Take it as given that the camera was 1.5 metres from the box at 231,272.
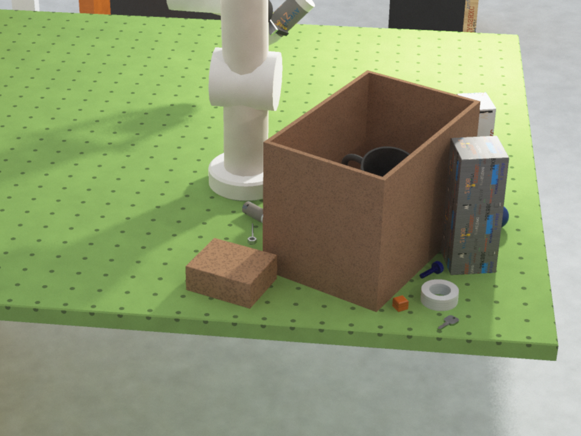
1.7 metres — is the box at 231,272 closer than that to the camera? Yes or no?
Yes.
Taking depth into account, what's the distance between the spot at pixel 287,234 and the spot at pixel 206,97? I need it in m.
0.5 metres
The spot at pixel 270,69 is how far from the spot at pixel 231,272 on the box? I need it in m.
0.3 metres
